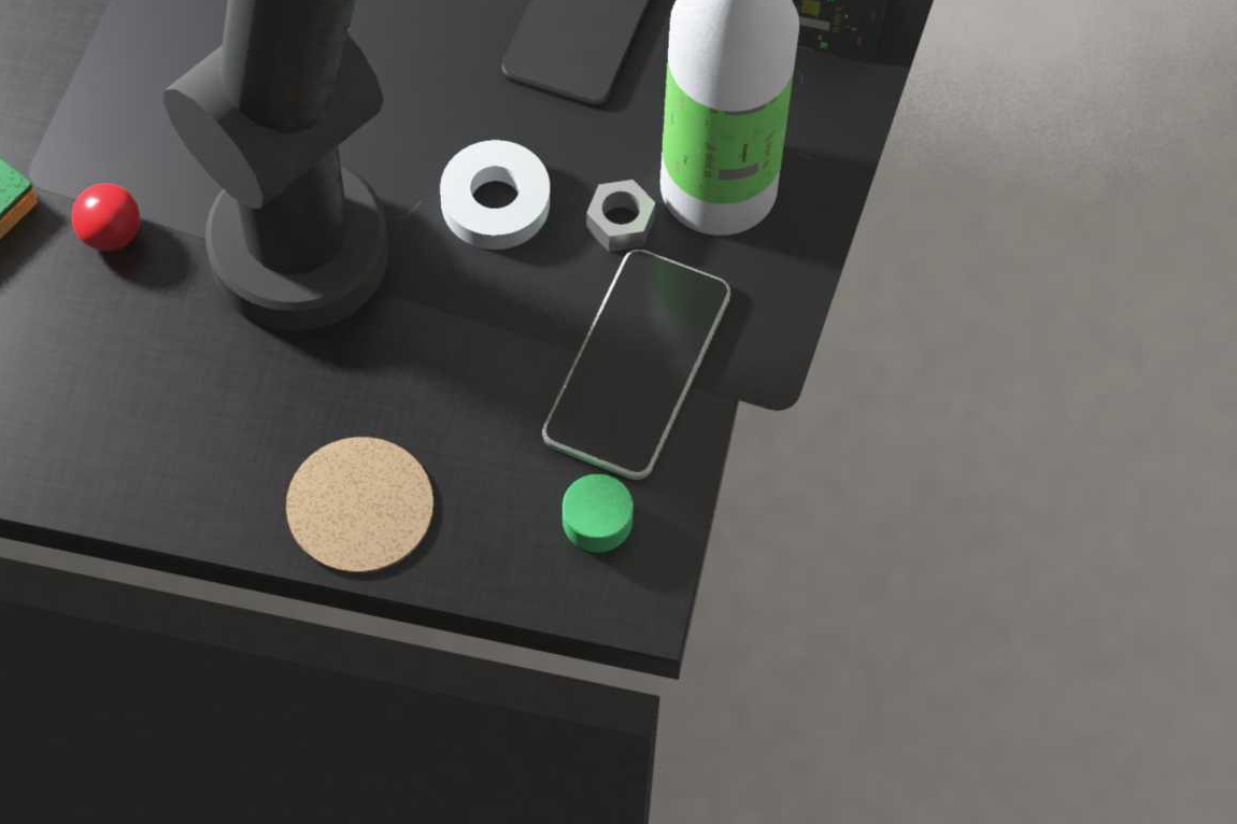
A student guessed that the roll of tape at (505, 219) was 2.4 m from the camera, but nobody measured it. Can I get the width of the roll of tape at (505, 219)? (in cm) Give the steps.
Depth ≈ 181.4 cm
Opposite edges: (441, 195), (549, 195)
Size in the image = 549 - 441 = 108 px
Focal length ≈ 2830 px
Real size = depth * size in the image / focal length = 181.4 * 108 / 2830 = 6.9 cm
